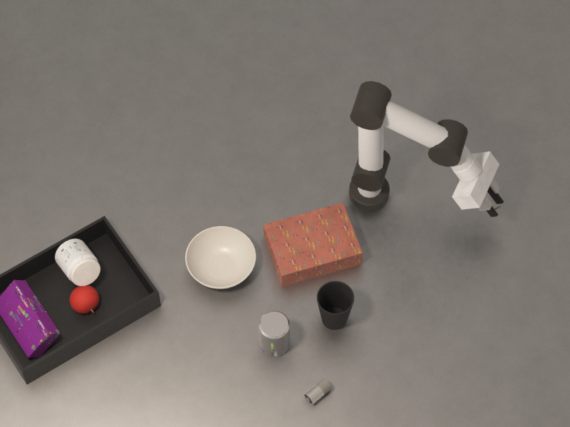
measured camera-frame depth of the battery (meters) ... 3.75
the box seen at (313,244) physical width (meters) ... 0.22
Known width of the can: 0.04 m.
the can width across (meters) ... 0.04
